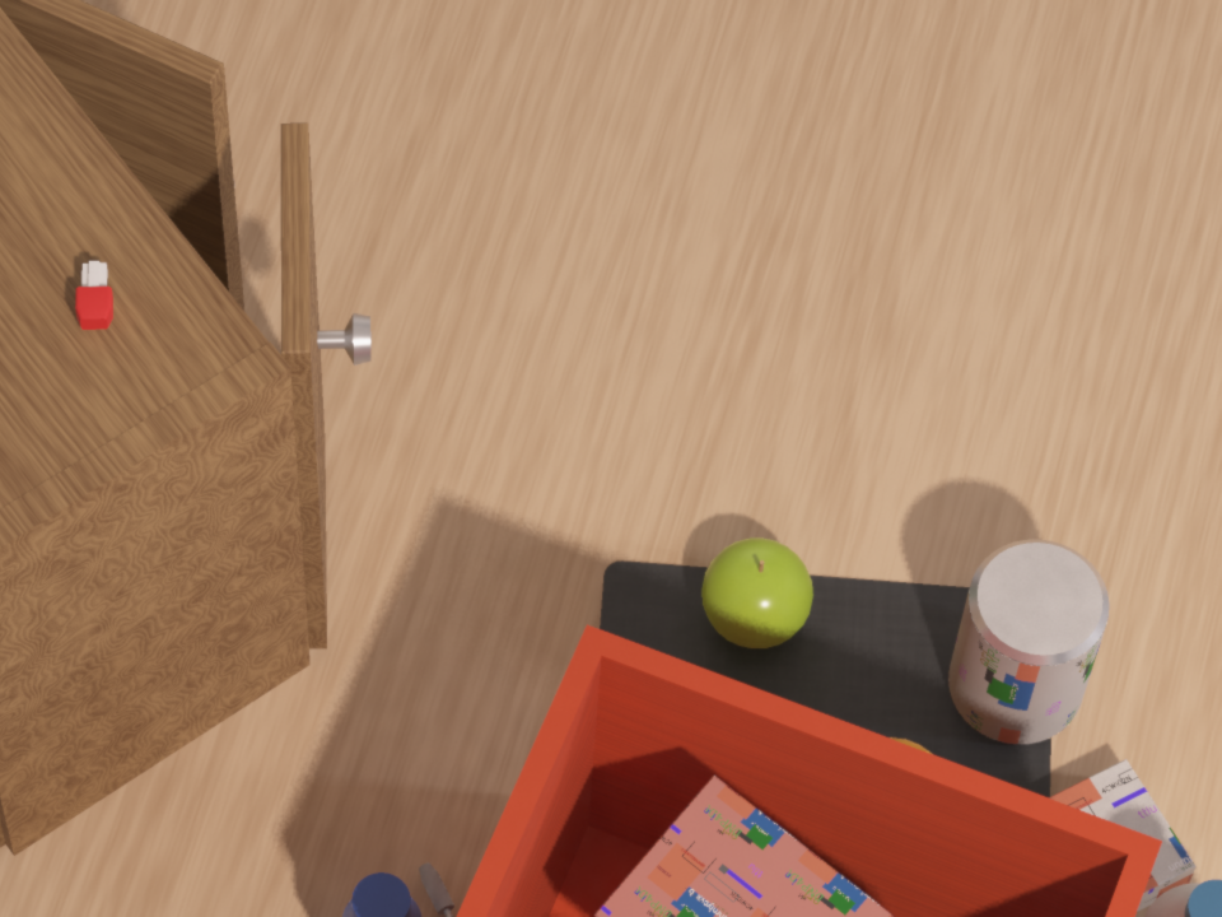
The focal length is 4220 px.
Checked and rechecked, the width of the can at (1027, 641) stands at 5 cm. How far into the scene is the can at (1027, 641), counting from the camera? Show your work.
Real span ≈ 5.0 cm (from the question)
Endpoints: (961, 621), (1094, 662)
Span in pixels = √((1094 − 961)² + (662 − 621)²) = 139 px
Depth = focal length × real span ÷ span in pixels = 4220 × 5.0 ÷ 139 = 151.8 cm
